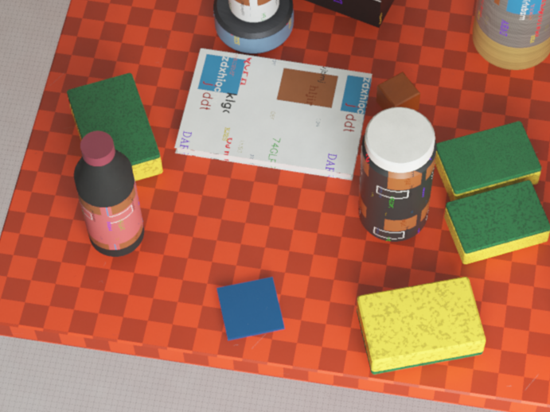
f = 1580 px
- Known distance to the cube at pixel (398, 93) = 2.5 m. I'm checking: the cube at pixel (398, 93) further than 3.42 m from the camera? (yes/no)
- no
